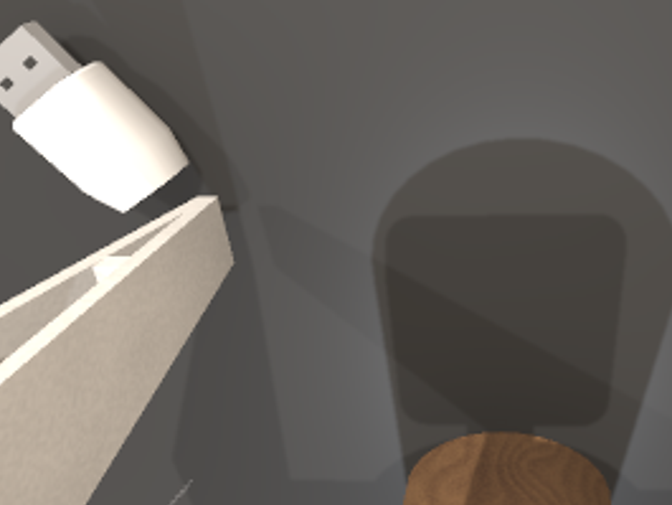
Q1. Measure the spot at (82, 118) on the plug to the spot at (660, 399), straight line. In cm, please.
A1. 11.8 centimetres

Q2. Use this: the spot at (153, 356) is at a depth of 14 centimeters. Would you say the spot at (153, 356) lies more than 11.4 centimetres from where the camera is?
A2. Yes.

